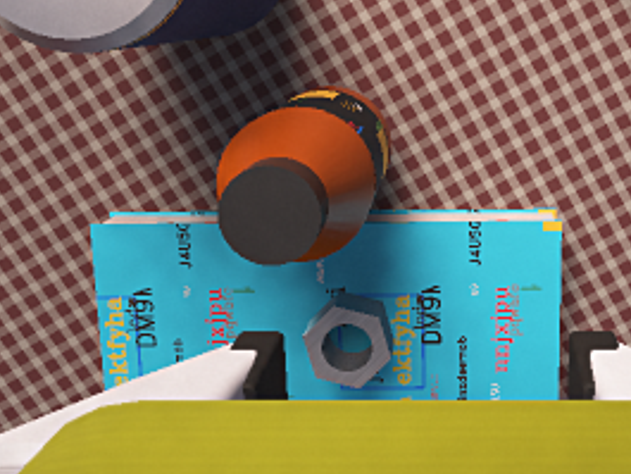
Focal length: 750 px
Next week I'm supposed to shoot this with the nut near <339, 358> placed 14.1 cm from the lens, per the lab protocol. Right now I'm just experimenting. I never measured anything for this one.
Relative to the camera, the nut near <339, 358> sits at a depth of 33 cm.
